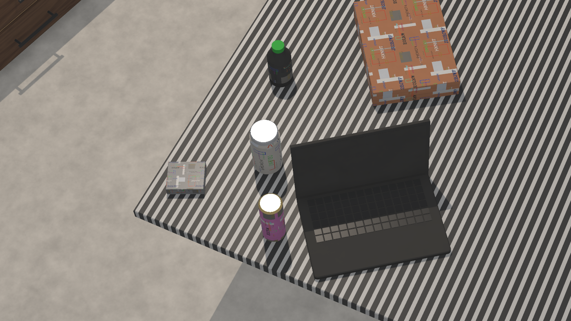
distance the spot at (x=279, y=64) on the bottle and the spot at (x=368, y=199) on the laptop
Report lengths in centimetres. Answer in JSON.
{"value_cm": 39}
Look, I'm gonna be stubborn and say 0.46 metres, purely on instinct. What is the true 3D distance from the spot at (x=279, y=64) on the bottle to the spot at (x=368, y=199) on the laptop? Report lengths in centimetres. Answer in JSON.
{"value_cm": 39}
